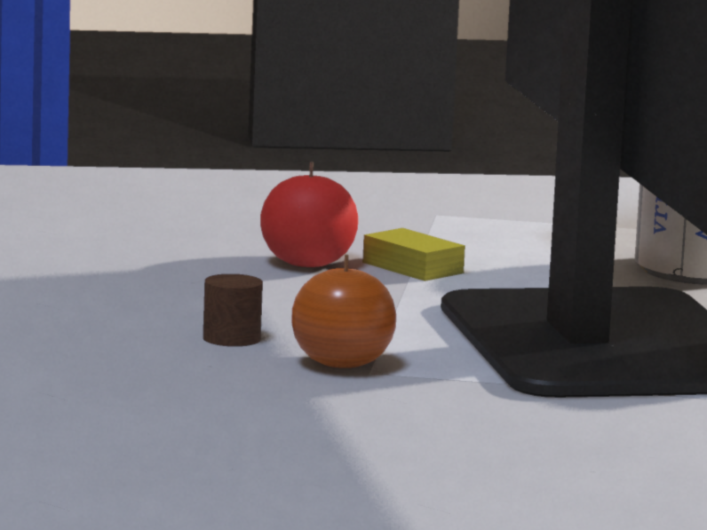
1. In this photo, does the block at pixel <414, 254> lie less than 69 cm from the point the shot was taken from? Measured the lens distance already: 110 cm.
no
